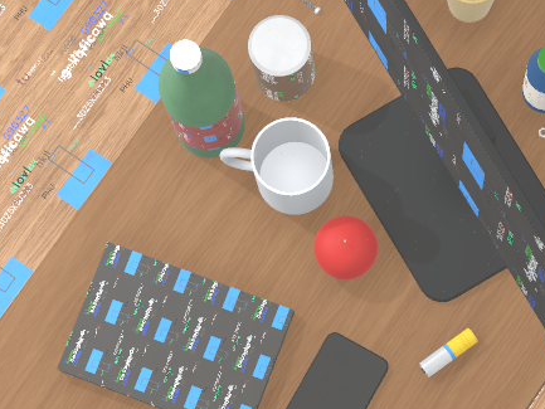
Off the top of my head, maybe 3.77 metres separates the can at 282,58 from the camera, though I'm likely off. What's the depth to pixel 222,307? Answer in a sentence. The depth is 2.5 metres.
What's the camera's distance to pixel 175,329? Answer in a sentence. Its depth is about 2.5 metres.
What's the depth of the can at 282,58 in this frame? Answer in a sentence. I'd estimate 2.45 metres.
